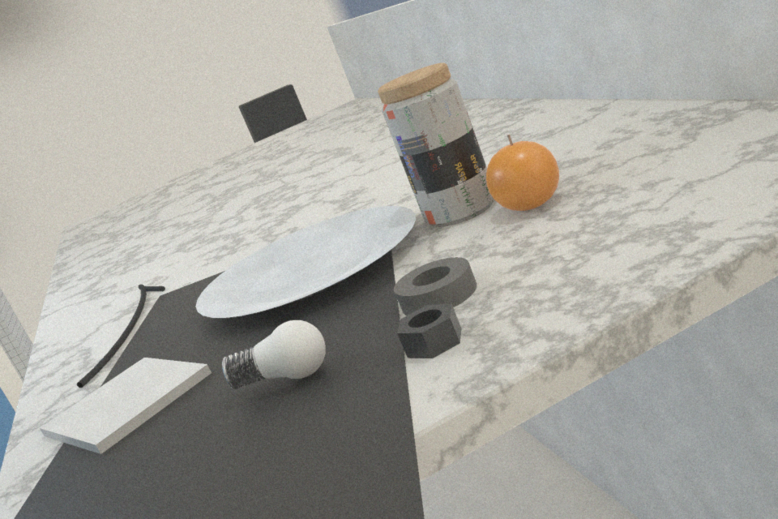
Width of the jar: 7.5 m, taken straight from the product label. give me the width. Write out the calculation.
7.5 m can't be right, so I'll go by the picture.
Distance: about 78.2 cm
Endpoints: (400, 159), (474, 133)
Span in the image = sqrt((474 - 400)^2 + (159 - 133)^2) = 78 px
Focal length: about 810 px
Physical span = distance * span in the image / focal length = 78.2 * 78 / 810 = 7.5 cm
